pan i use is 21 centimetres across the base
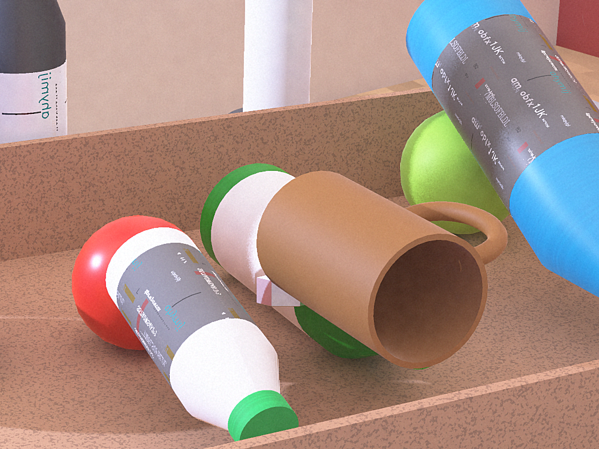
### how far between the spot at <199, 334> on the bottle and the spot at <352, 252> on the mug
8.2 centimetres

